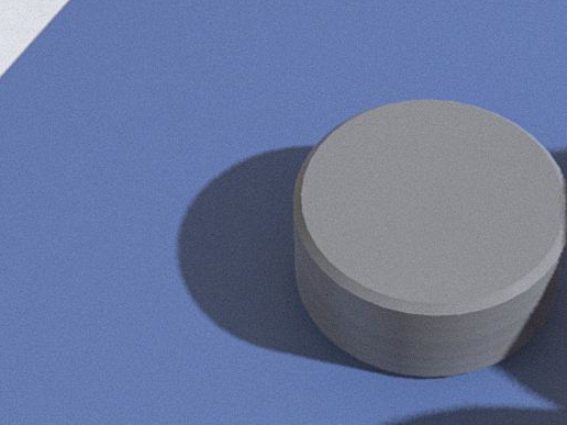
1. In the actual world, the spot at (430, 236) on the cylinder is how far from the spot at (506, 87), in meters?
~0.064 meters
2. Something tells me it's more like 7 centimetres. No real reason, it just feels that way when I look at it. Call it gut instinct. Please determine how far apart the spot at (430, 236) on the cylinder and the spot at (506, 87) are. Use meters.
~0.064 meters
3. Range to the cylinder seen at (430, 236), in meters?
~0.262 meters
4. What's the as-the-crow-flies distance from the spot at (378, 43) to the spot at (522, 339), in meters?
~0.082 meters
